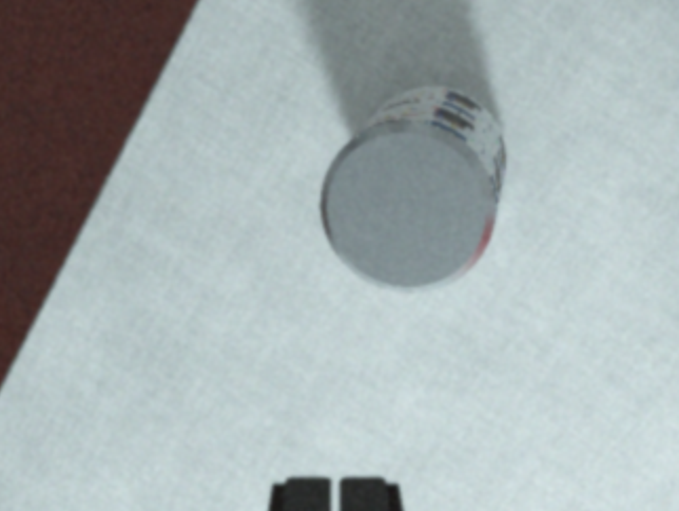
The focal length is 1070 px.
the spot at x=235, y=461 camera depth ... 620 mm
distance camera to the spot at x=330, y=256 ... 573 mm
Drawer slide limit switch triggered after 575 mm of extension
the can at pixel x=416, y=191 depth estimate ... 440 mm
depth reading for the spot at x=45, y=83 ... 1262 mm
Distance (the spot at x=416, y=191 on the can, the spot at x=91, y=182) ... 913 mm
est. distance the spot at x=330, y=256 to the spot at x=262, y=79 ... 100 mm
